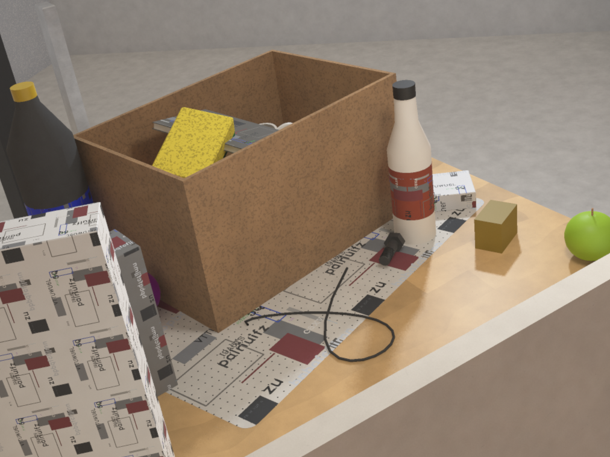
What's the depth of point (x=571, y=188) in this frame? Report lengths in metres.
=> approximately 2.684 m
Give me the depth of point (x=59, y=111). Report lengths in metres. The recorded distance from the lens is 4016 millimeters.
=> 4.016 m
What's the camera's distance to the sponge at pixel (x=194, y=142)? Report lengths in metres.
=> approximately 1.064 m
